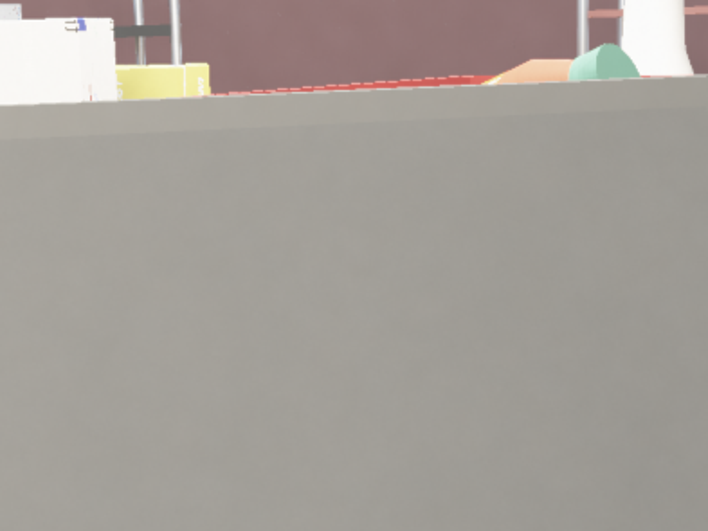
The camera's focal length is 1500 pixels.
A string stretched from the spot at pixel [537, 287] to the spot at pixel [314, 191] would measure 0.049 metres.
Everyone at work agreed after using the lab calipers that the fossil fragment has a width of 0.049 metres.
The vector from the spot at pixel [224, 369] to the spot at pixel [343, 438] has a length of 0.026 metres.
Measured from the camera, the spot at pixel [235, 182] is 0.302 metres away.
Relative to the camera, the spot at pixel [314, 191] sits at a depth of 0.305 metres.
